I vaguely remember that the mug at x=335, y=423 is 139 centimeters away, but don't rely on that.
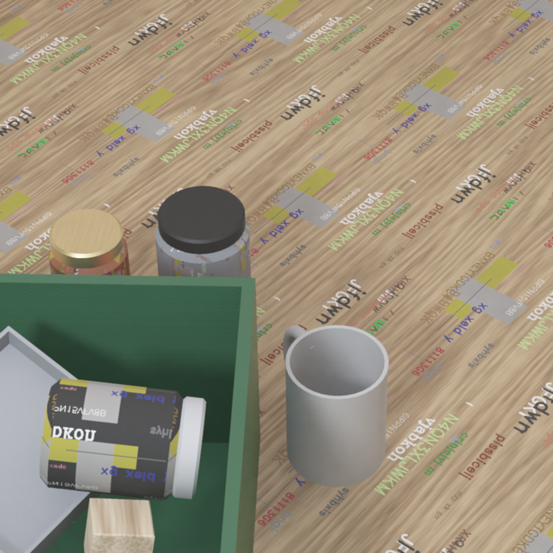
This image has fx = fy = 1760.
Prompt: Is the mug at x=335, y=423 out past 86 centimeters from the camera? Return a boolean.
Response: true

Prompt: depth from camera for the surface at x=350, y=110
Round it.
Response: 168 centimeters

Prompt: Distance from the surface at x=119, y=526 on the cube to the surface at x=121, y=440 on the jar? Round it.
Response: 5 centimeters

